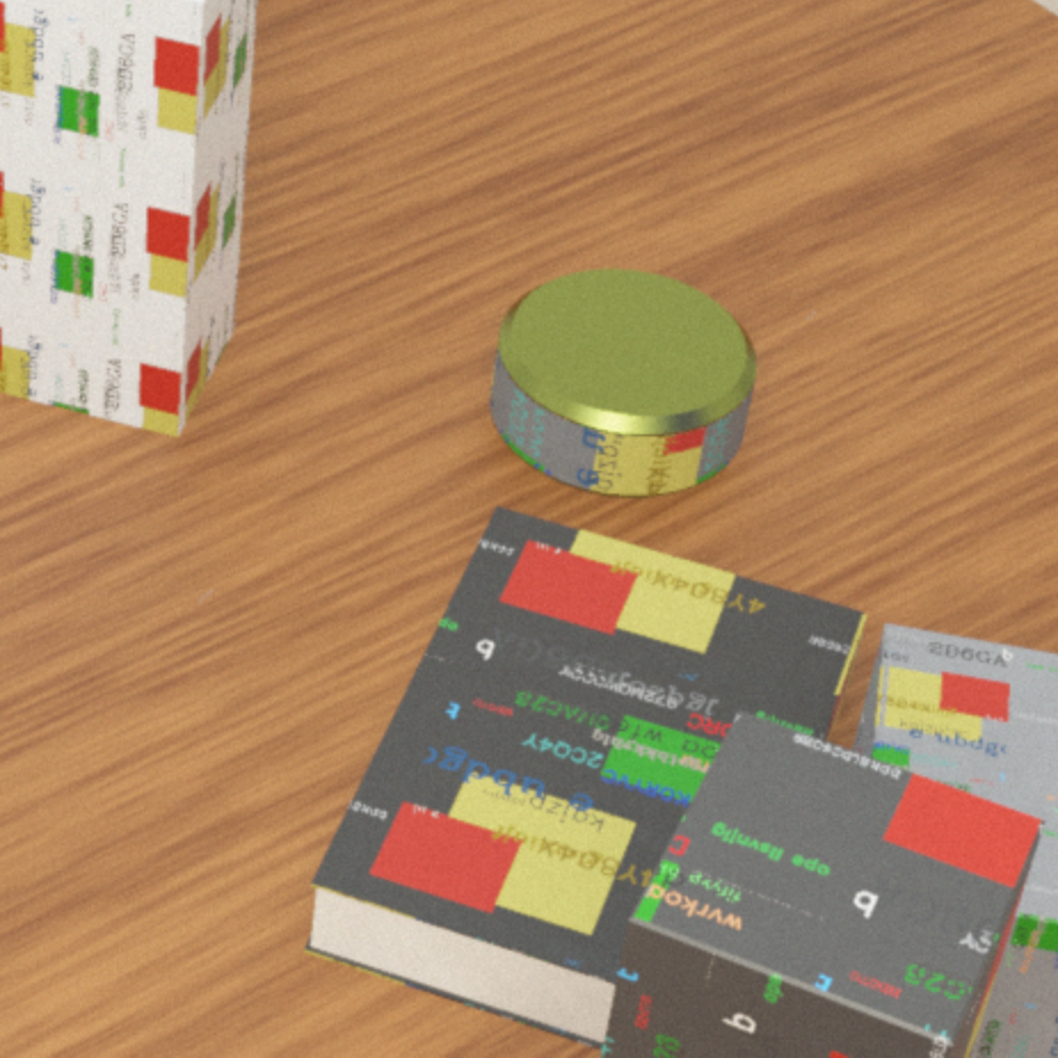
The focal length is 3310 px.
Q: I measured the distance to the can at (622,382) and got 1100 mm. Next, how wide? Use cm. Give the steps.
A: Distance ≈ 110.0 cm (your figure)
Opposite edges: (496, 358), (747, 408)
Size in pixels = √((747 - 496)² + (408 - 358)²) = 256 px
Physical size = distance × size in pixels / focal length = 110.0 × 256 / 3310 = 8.5 cm
